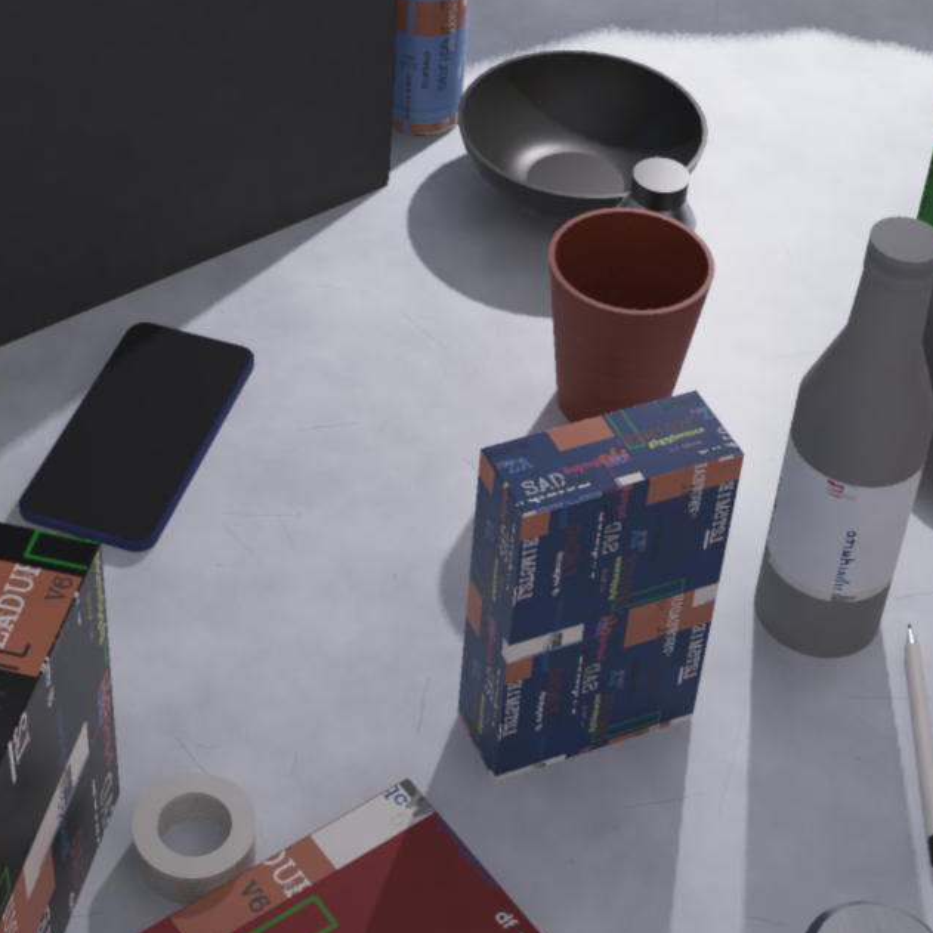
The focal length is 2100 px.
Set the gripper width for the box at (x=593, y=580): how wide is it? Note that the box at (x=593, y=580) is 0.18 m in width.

0.18 m

